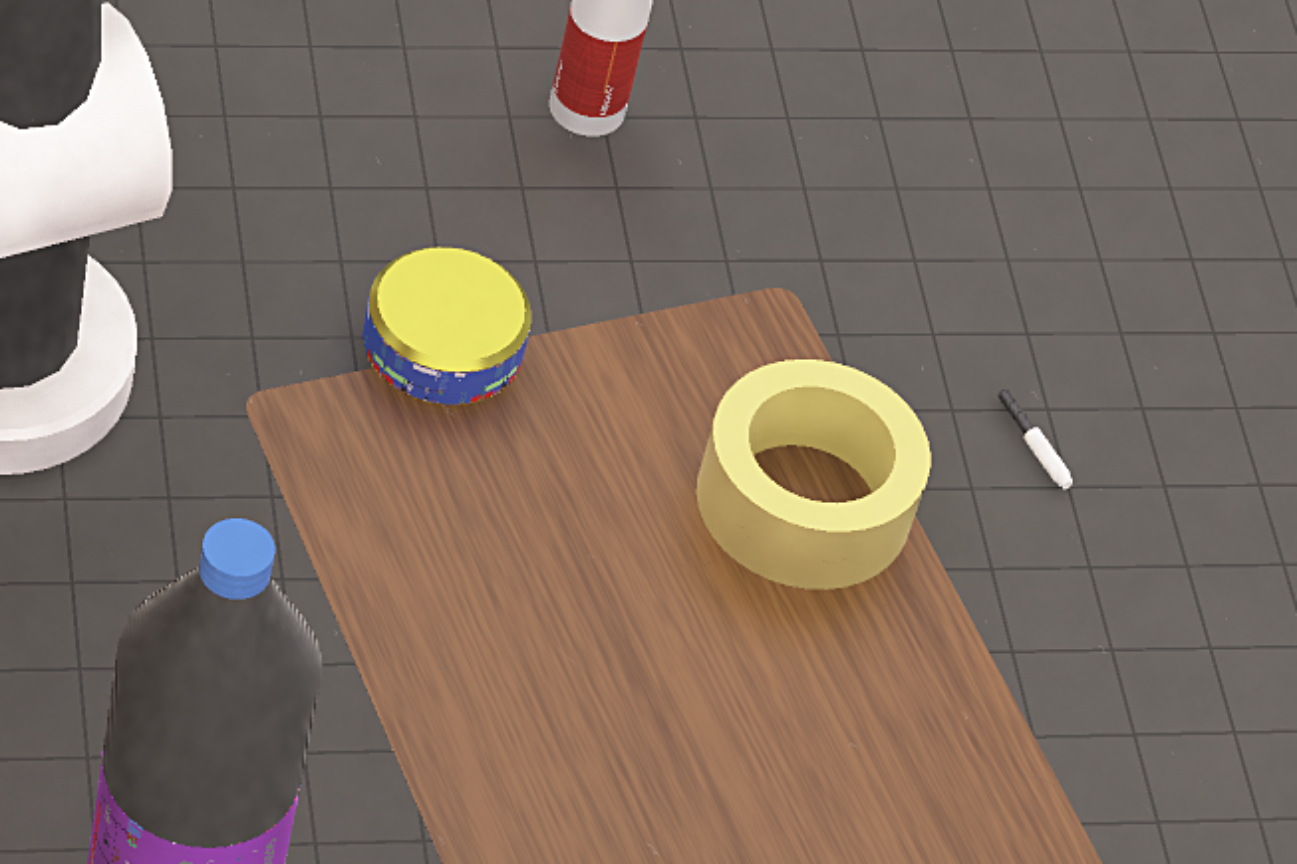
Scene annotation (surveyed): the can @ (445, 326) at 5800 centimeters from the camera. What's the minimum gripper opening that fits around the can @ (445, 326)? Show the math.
5800 centimeters can't be right, so I'll go by the picture.
Distance: about 234.1 cm
Edges: (366, 310), (526, 342)
Apparent span = sqrt((526 - 366)^2 + (342 - 310)^2) = 163 px
Focal length: about 4550 px
Actual span = distance * apparent span / focal length = 234.1 * 163 / 4550 = 8.4 cm
